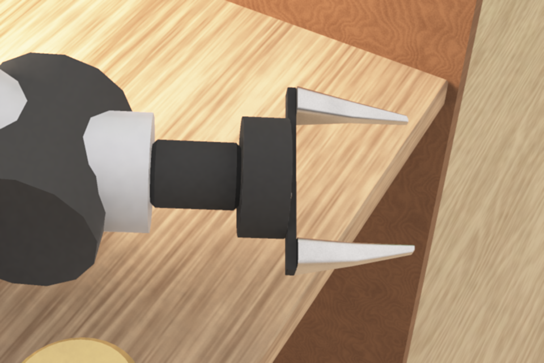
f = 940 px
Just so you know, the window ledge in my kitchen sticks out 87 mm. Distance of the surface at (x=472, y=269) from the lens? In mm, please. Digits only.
1518

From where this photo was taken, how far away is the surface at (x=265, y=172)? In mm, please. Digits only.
559

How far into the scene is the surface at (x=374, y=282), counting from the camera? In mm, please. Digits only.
1070

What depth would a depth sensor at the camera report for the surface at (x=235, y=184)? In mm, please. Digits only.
575

